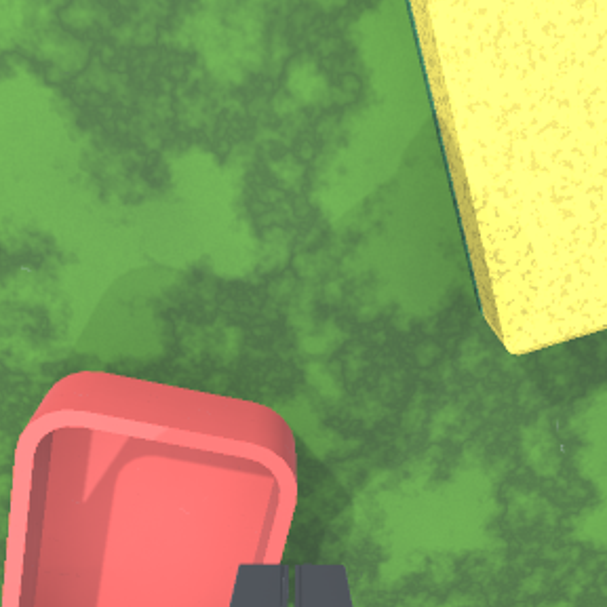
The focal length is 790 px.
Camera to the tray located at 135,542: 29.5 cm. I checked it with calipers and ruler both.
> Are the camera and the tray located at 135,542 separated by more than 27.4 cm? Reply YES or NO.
YES
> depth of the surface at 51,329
The camera is 27.2 cm from the surface at 51,329.
